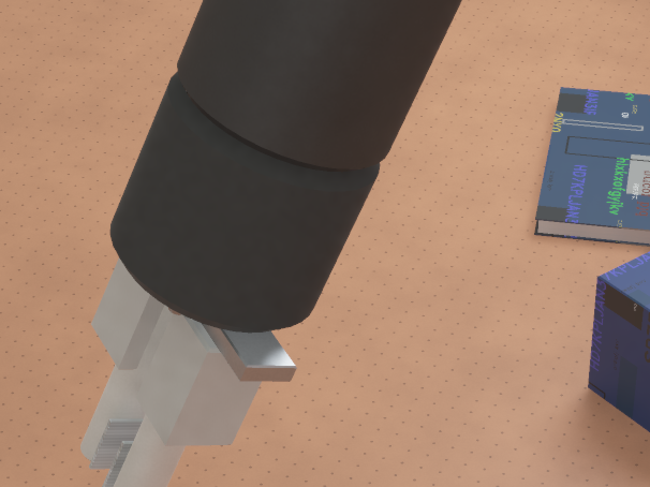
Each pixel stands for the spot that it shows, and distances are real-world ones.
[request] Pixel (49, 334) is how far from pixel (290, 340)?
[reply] roughly 13.2 cm
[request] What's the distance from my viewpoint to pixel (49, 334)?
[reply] 110.2 cm.
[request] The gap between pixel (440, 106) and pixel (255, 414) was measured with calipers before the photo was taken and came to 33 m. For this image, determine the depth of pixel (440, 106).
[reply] It's roughly 129.6 cm from the lens.
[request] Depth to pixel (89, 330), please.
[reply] About 110.4 cm from the camera.
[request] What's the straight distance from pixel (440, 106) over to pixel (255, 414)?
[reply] I think there's been a mix-up: it looks like 32.7 cm, not 33 m.
